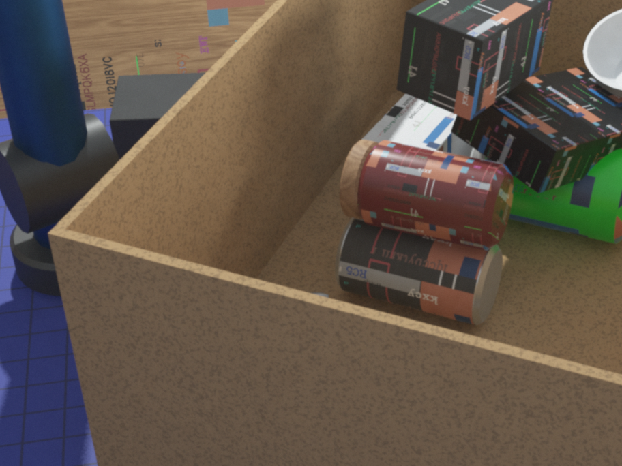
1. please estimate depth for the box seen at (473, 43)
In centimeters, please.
roughly 95.8 cm
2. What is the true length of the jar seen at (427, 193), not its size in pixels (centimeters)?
roughly 13.3 cm
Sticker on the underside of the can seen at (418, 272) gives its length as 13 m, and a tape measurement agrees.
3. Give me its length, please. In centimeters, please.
That 13 m doesn't fit this picture. I'd estimate 13 cm.
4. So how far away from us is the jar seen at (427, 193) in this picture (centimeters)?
roughly 95.1 cm
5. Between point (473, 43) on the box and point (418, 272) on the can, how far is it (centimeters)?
roughly 18.2 cm
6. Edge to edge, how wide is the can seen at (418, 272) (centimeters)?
roughly 5.7 cm
